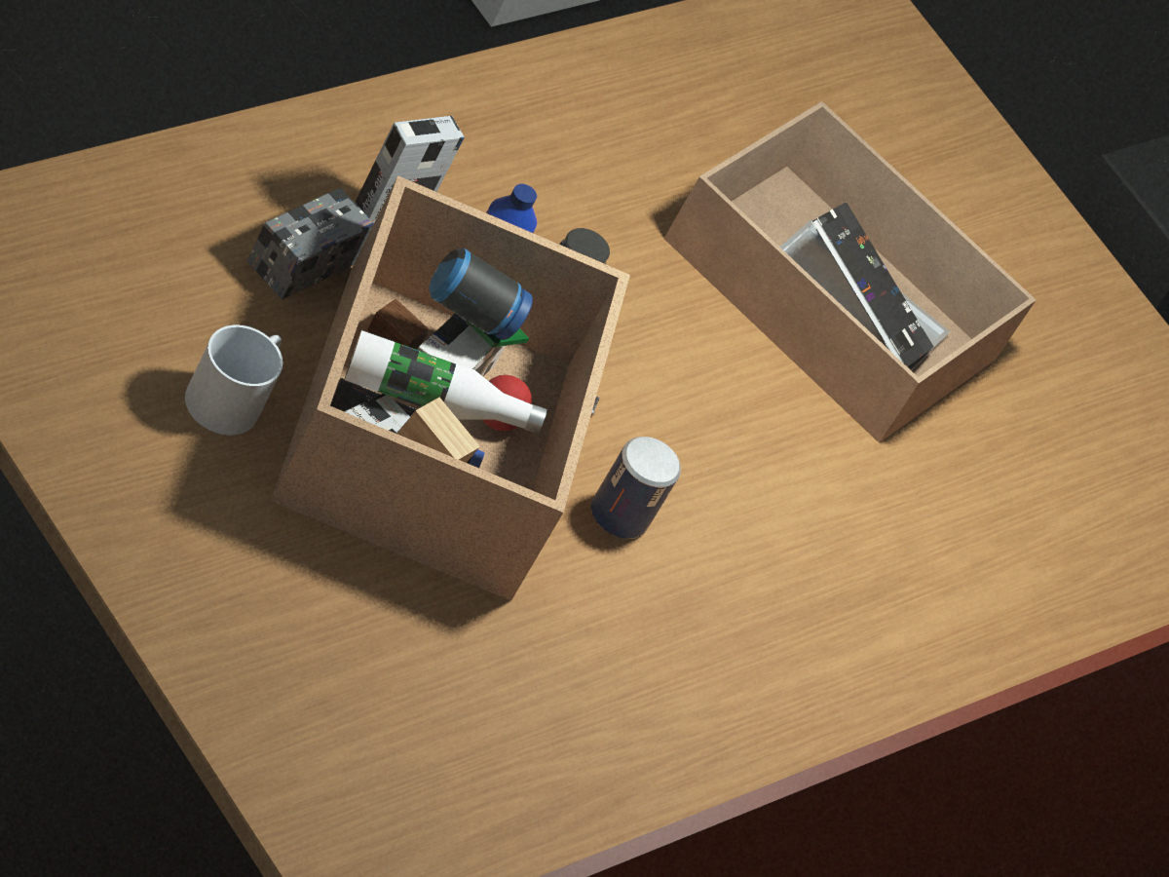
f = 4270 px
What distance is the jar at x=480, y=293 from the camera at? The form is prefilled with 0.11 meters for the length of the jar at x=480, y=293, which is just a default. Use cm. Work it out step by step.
True span ~ 11.8 cm
Edges: (438, 267), (523, 322)
Apparent span = sqrt((523 - 438)**2 + (322 - 267)**2) = 101 px
Distance = focal length * true span / apparent span = 4270 * 11.8 / 101 = 498.9 cm
